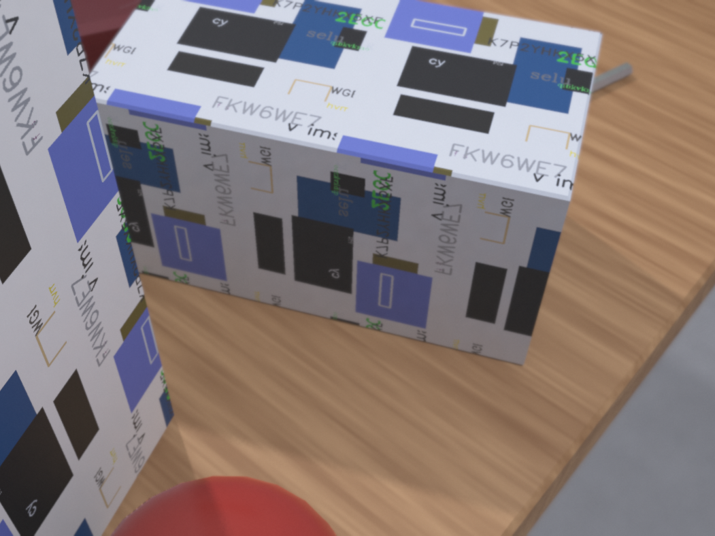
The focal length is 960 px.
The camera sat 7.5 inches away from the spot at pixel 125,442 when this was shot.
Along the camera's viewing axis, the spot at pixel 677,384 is 36.4 inches out.
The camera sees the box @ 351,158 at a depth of 7.3 inches.
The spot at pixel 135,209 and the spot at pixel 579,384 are 4.3 inches apart.
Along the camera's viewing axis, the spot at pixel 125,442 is 7.5 inches out.
